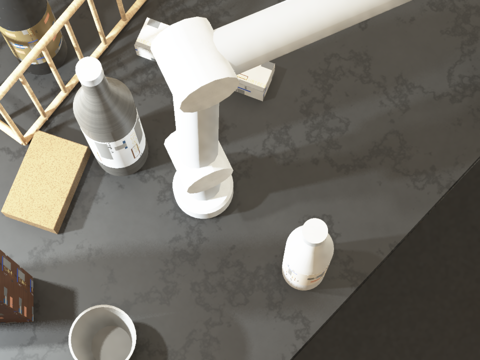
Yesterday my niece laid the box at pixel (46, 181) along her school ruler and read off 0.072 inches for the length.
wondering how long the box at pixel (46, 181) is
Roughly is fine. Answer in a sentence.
0.072 inches can't be right. It looks like about 5 inches.
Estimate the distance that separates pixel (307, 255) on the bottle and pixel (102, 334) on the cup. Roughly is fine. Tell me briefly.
13 inches
